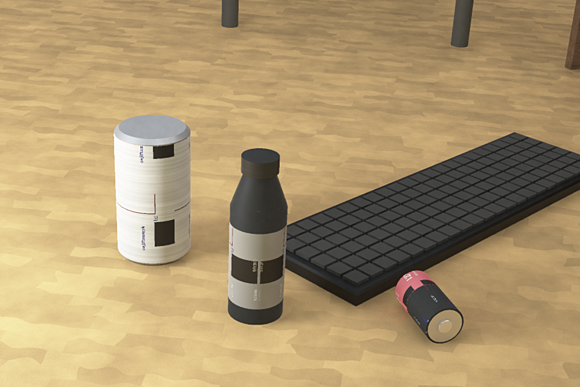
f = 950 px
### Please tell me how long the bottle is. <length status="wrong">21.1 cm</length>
14.5 cm

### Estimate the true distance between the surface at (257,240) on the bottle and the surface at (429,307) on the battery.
14.6 cm

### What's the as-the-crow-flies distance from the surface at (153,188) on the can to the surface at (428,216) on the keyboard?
28 cm

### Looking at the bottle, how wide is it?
4.5 cm

